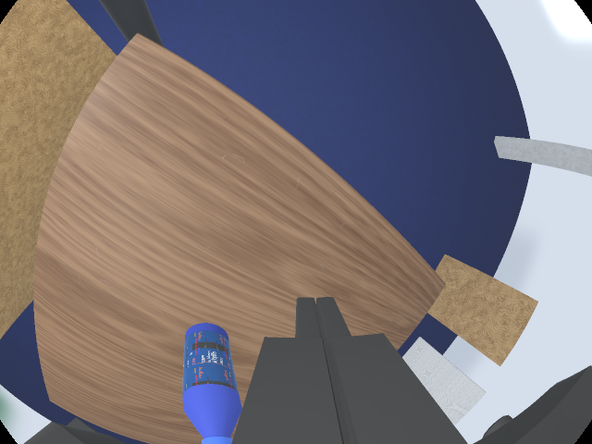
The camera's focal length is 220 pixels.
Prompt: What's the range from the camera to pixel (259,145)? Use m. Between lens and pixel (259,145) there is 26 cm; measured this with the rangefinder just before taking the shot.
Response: 0.26 m

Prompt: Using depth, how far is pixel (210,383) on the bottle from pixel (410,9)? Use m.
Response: 2.826 m

